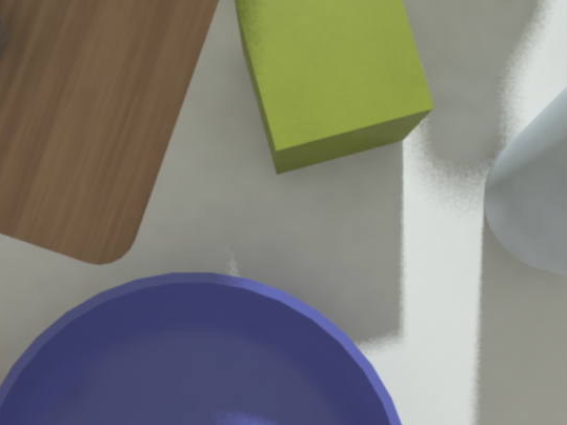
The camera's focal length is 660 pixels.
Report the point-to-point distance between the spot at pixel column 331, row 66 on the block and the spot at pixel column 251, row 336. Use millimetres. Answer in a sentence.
The direct distance between the spot at pixel column 331, row 66 on the block and the spot at pixel column 251, row 336 works out to 87 mm.
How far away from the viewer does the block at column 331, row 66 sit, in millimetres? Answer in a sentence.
The distance from the camera to the block at column 331, row 66 is 184 mm.
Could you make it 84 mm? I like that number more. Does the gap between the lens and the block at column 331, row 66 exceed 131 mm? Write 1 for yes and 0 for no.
1
